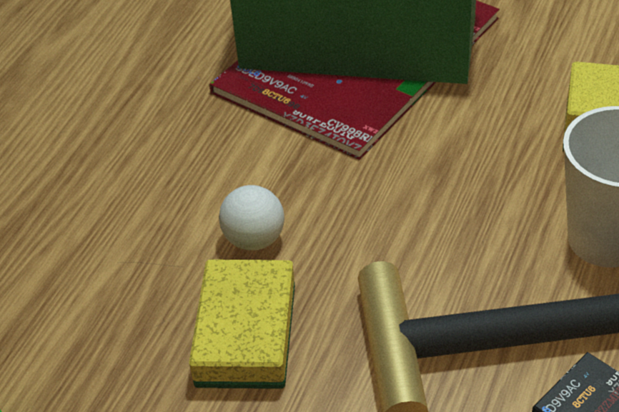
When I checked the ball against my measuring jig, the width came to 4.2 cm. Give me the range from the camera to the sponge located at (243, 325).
73.3 cm

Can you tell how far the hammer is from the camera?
73.8 cm

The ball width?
4.2 cm

